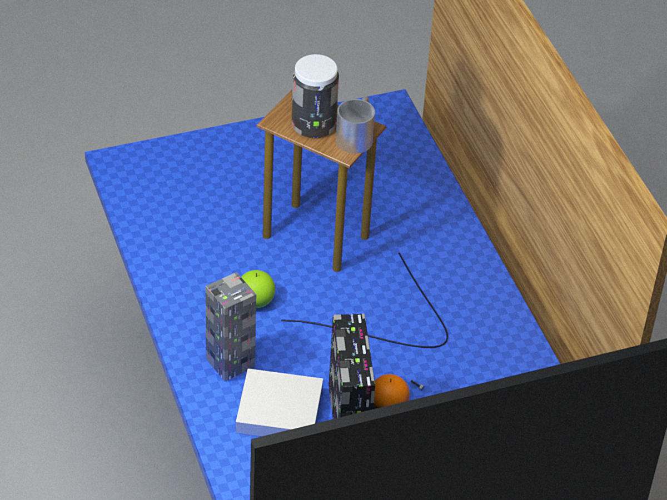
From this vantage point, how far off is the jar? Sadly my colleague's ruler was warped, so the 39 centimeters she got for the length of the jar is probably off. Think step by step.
Actual size ≈ 16.4 cm
Edges: (312, 138), (317, 54)
Apparent size = √((317 − 312)² + (138 − 54)²) = 84 px
Focal length ≈ 1900 px
Depth = focal length × actual size / apparent size = 1900 × 16.4 / 84 = 371.0 cm
